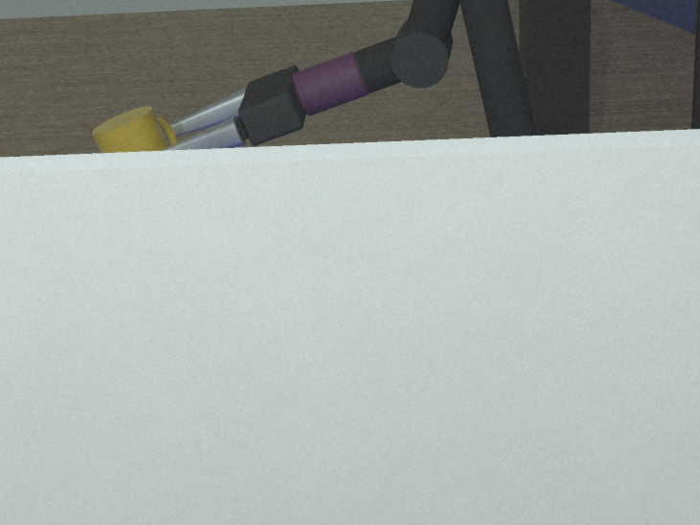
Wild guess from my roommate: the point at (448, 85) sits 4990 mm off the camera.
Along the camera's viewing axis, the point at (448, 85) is 4810 mm out.
